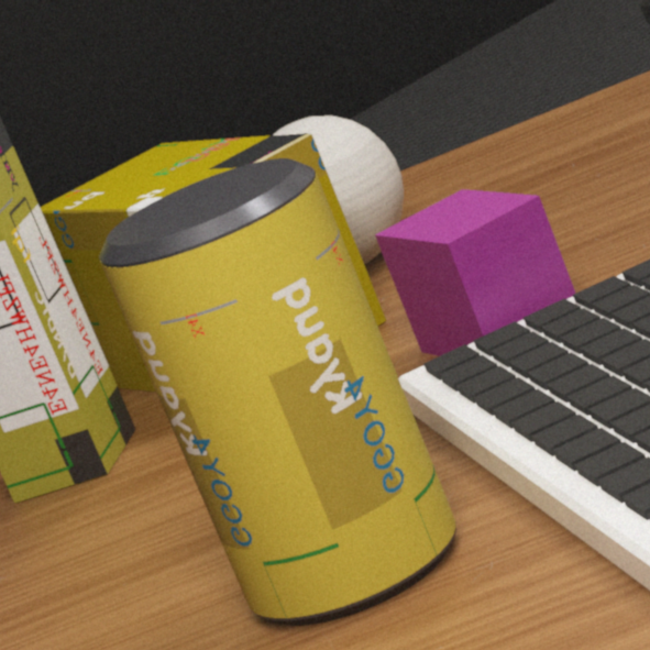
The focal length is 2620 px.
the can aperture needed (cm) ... 6.5
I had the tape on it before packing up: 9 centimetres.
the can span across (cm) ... 9
